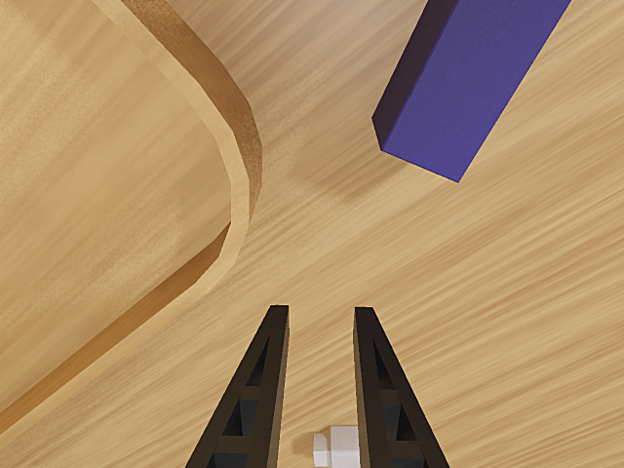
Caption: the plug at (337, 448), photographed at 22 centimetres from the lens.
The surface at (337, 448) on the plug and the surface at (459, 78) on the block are 17.4 centimetres apart.
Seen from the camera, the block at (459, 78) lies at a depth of 11.8 centimetres.
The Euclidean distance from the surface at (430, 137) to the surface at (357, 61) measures 4.1 centimetres.
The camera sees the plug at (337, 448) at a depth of 22 centimetres.
